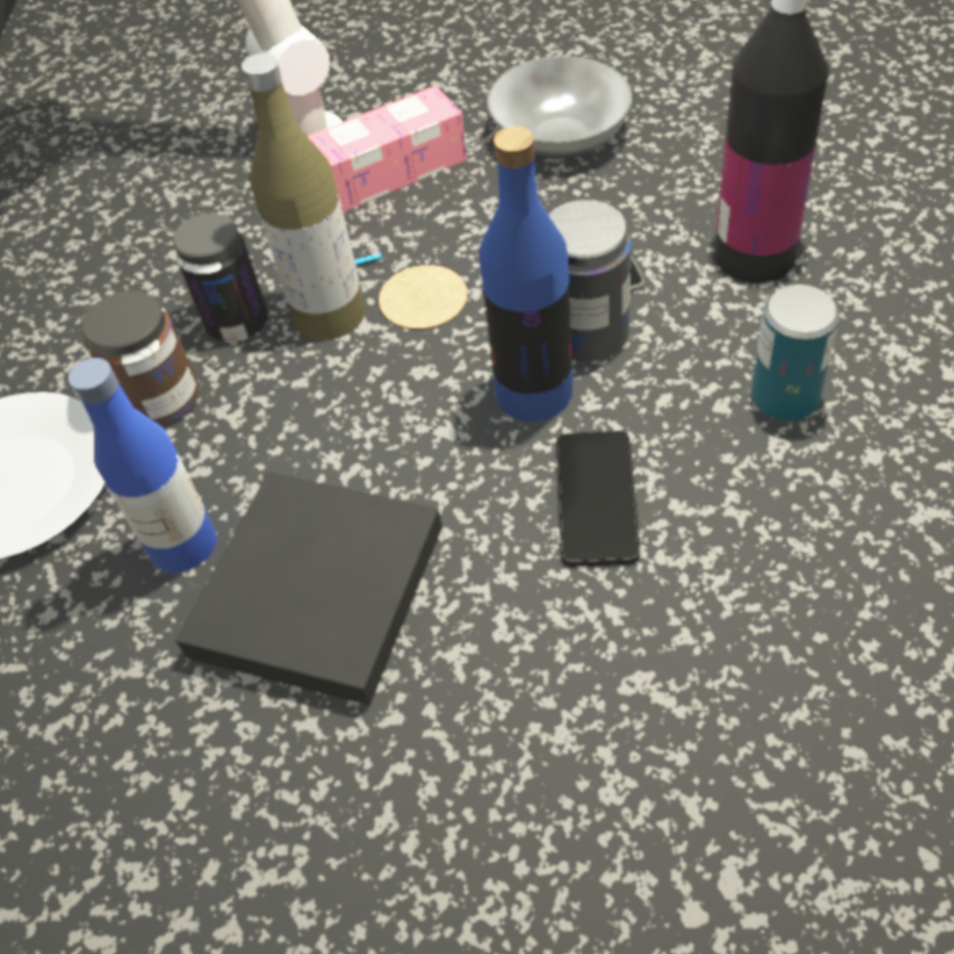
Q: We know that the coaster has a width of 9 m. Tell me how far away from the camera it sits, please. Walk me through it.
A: 9 m can't be right, so I'll go by the picture.
True size: about 9.0 cm
Endpoints: (380, 297), (465, 297)
Size in pixels = 465 - 380 = 85 px
Focal length: about 1110 px
Distance = focal length * true size / size in pixels = 1110 * 9.0 / 85 = 117.5 cm
